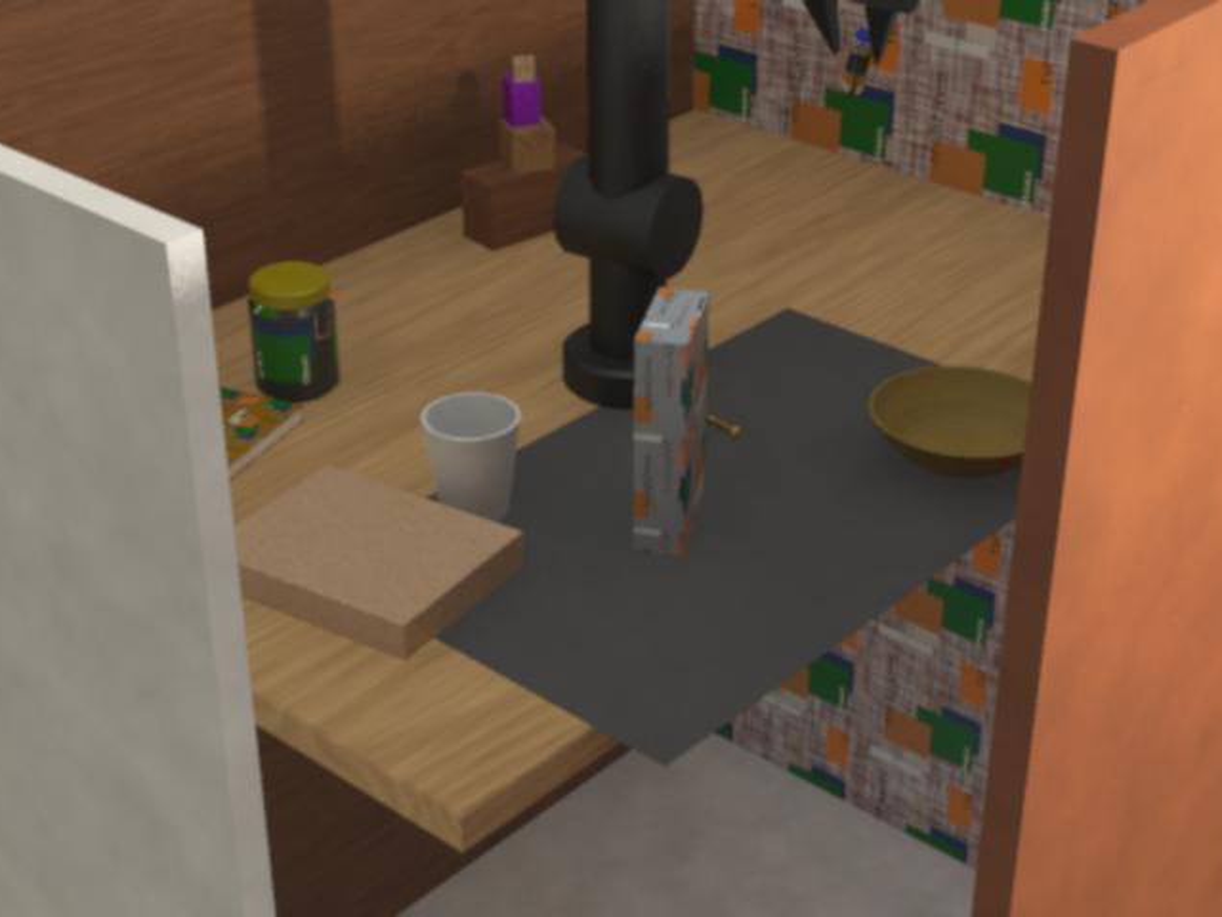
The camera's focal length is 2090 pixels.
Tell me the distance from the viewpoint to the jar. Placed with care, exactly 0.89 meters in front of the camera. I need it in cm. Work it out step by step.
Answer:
Distance: about 89.0 cm (from the question)
No estimate is needed, so the answer is 89.0 cm.
